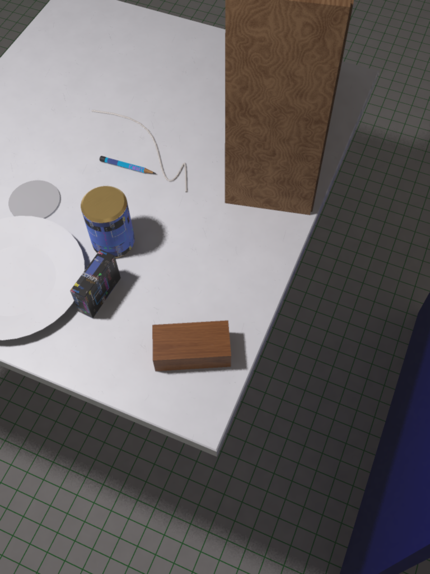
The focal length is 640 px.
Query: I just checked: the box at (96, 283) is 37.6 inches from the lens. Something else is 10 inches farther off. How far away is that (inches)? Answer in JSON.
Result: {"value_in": 47.6}
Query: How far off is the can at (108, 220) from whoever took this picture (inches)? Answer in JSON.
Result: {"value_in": 38}
